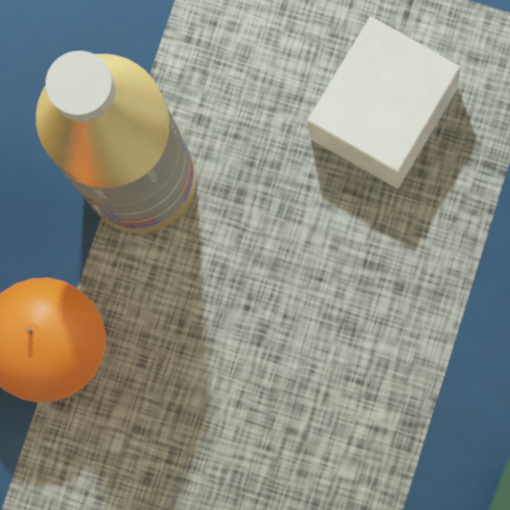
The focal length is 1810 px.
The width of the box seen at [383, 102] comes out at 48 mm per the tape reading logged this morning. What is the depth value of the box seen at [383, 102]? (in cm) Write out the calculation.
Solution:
Real size = 4.8 cm (given)
Edge pixels: (336, 73), (432, 130)
Size in the image = sqrt((432 - 336)^2 + (130 - 73)^2) = 112 px
Distance = focal length * real size / size in the image = 1810 * 4.8 / 112 = 77.6 cm
